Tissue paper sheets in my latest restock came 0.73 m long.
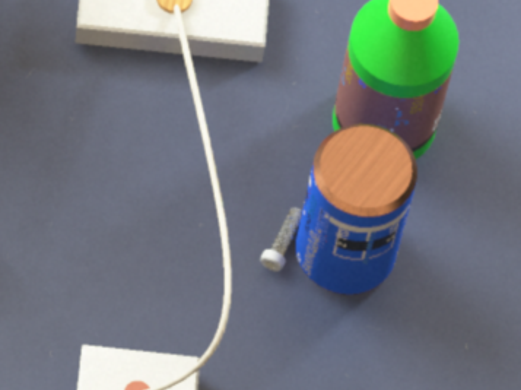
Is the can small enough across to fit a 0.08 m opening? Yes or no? yes
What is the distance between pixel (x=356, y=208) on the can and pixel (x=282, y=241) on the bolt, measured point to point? around 0.12 m
